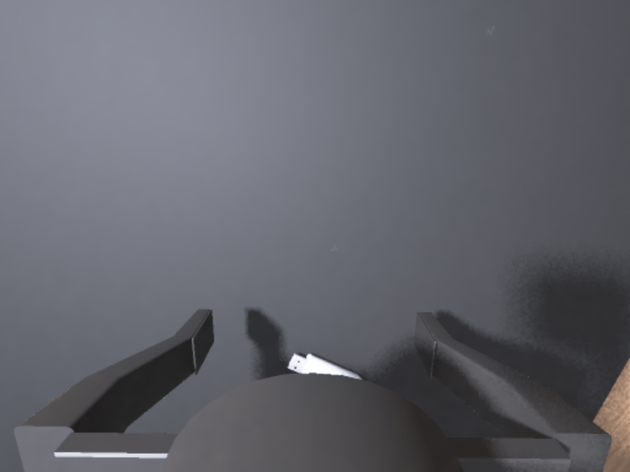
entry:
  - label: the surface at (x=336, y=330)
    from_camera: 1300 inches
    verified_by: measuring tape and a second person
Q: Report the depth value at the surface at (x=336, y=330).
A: It looks closer to 6.6 inches, so I'd double-check that 1300 inches.
